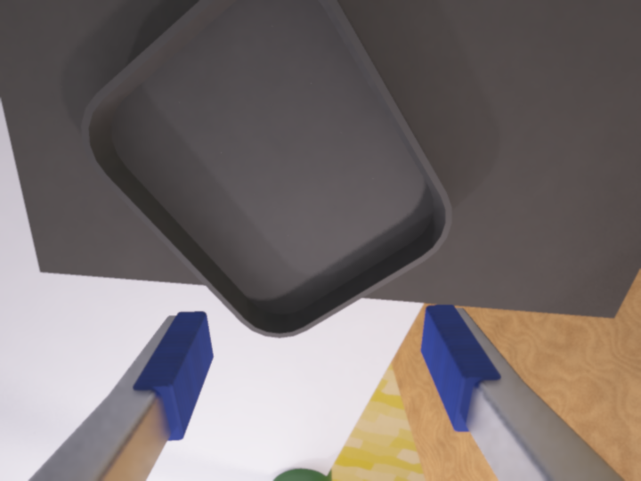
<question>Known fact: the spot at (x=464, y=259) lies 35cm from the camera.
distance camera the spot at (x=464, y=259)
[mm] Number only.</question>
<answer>350</answer>
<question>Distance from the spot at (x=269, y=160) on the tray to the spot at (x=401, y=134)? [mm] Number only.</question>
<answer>112</answer>
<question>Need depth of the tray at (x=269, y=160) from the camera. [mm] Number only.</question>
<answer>304</answer>
